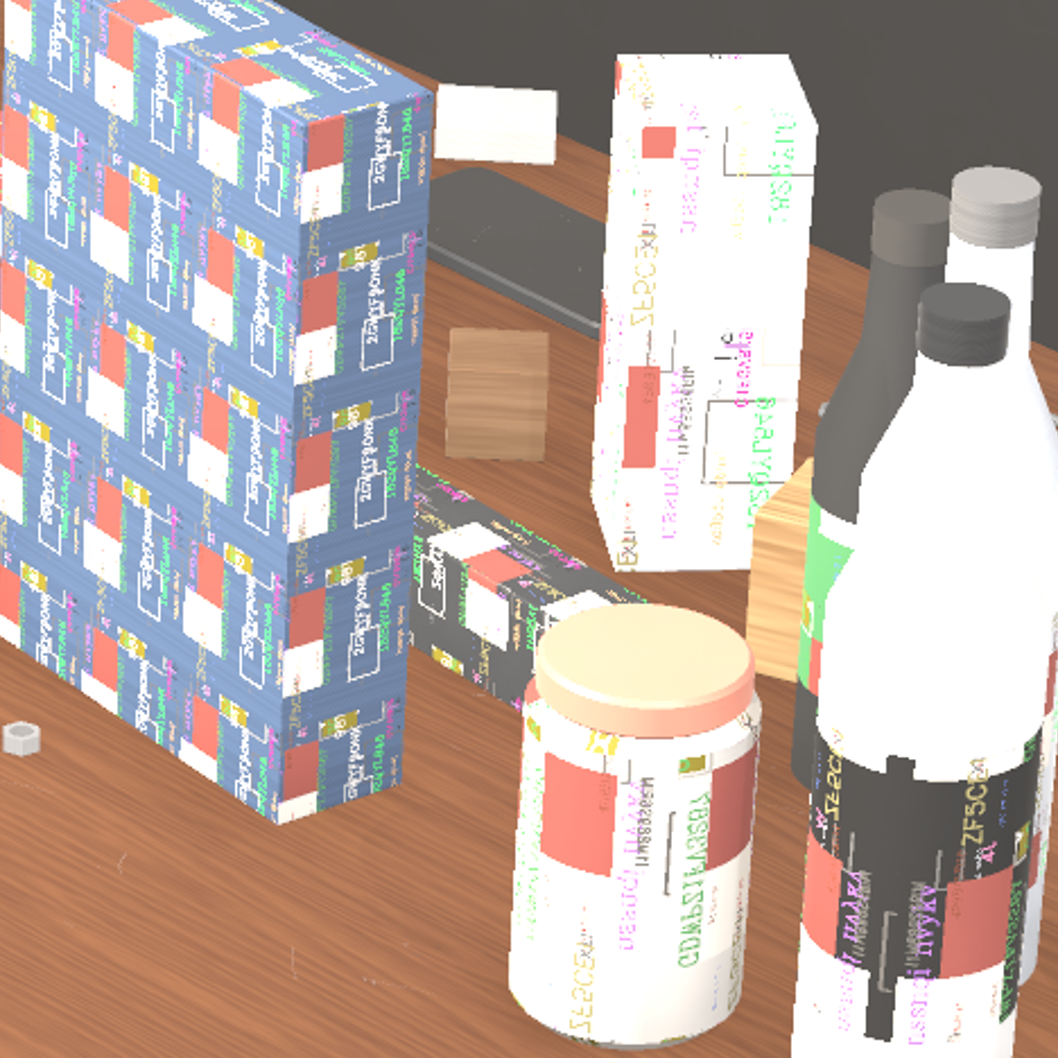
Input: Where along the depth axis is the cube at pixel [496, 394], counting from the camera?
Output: About 2.9 meters from the camera.
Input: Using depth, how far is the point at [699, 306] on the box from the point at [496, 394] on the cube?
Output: Approximately 0.14 meters.
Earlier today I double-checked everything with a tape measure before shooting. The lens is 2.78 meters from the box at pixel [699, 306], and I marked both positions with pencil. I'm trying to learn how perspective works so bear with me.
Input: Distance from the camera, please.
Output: Based on your figure, 2.78 meters.
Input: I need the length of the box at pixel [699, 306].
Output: 0.2 meters.
